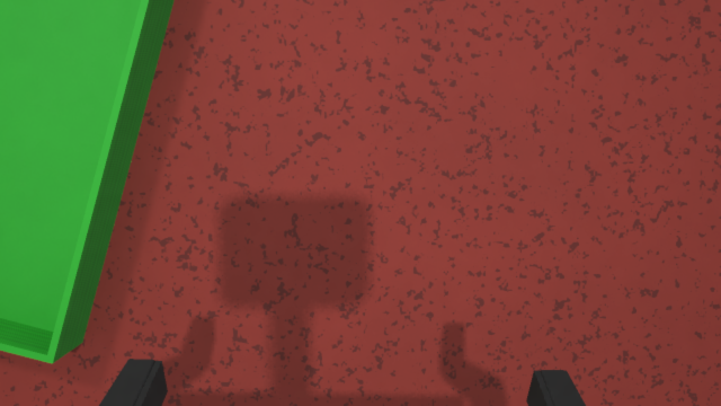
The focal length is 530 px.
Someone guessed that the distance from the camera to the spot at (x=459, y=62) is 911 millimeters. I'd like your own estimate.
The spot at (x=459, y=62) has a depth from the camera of 213 millimeters.
